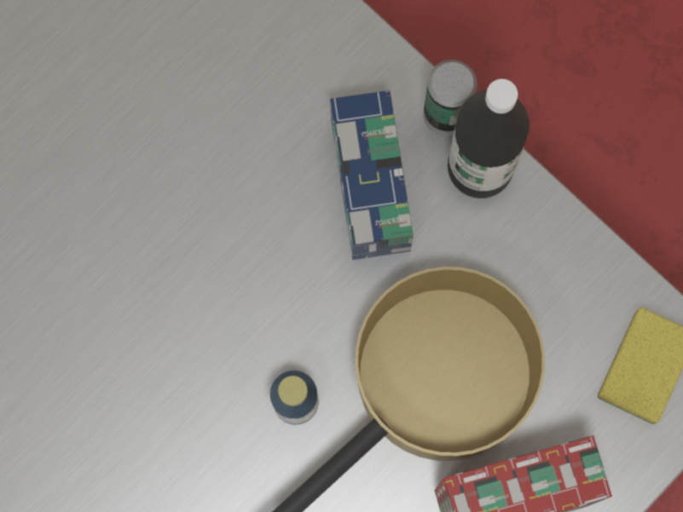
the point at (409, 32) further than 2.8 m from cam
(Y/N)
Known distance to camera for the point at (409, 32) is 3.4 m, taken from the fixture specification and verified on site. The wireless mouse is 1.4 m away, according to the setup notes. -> Y.
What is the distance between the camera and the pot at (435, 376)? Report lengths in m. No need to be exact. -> Approximately 2.4 m.
